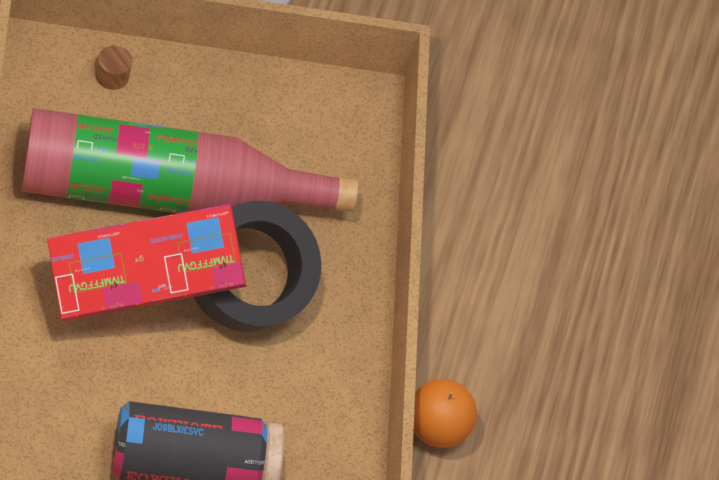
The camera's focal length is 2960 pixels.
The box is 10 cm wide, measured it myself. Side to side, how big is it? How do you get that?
Real size ≈ 10.0 cm (from the question)
There's nothing to calculate: the width is 10.0 cm.
